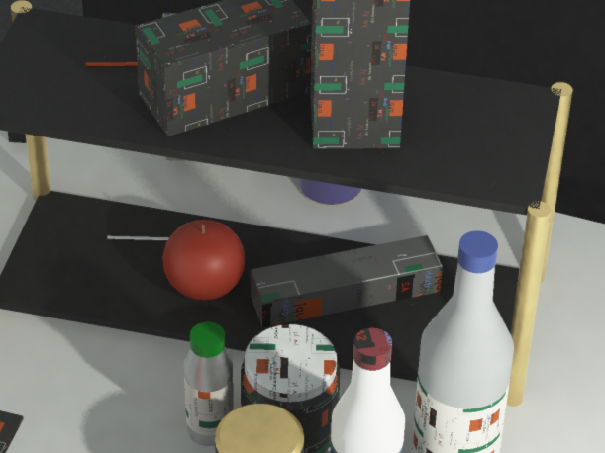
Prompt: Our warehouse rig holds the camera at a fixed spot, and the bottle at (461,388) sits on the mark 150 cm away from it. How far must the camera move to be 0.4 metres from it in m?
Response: 1.1 metres.

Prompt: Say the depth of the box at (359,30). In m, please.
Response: Approx. 1.51 metres.

